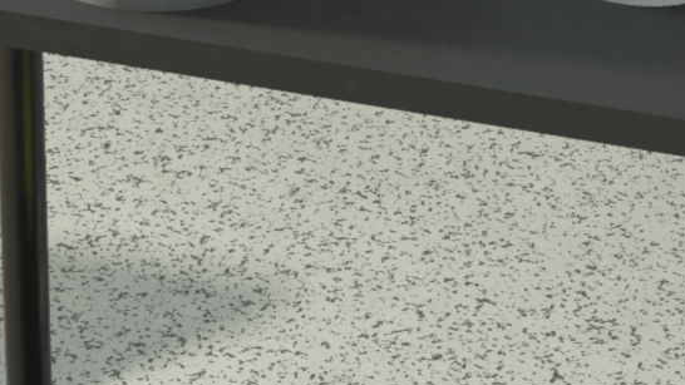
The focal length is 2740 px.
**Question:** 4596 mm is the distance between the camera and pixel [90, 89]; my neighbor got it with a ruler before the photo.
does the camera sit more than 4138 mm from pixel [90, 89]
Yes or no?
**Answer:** Yes.

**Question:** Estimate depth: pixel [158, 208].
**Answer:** 4271 mm.

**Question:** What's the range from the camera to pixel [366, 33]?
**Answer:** 1117 mm.

